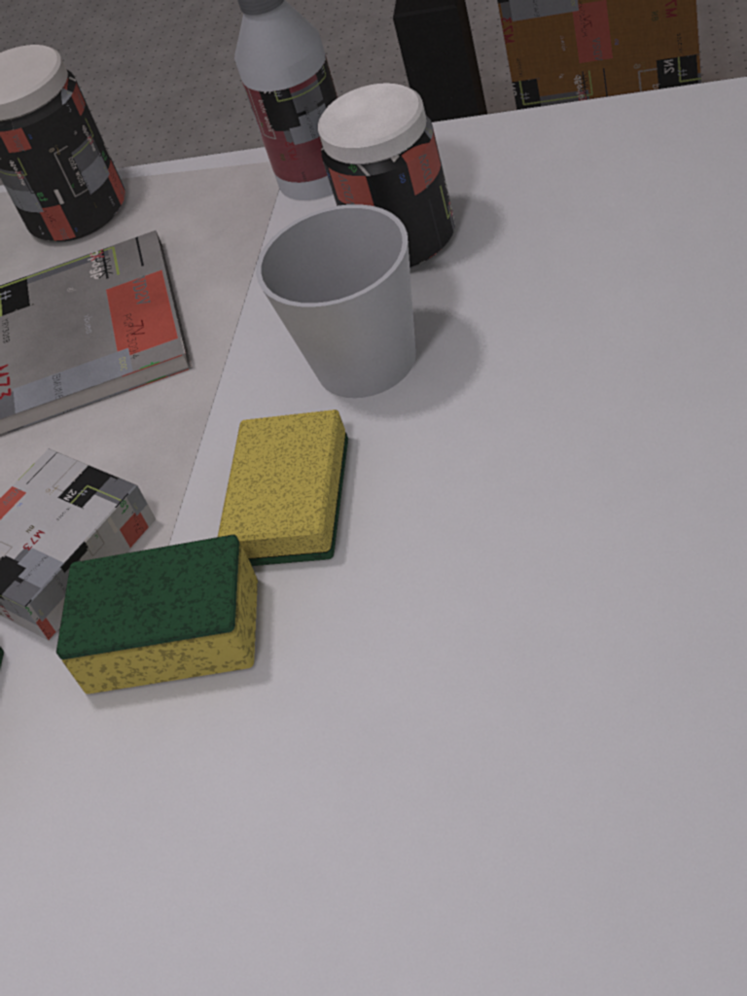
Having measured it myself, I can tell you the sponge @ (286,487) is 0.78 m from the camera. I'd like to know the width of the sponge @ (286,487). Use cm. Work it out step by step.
Distance: about 78.0 cm (from the question)
Edge pixels: (229, 479), (341, 493)
Span in pixels = sqrt((341 - 229)^2 + (493 - 479)^2) = 113 px
Focal length: about 1340 px
True span = distance * span in pixels / focal length = 78.0 * 113 / 1340 = 6.6 cm
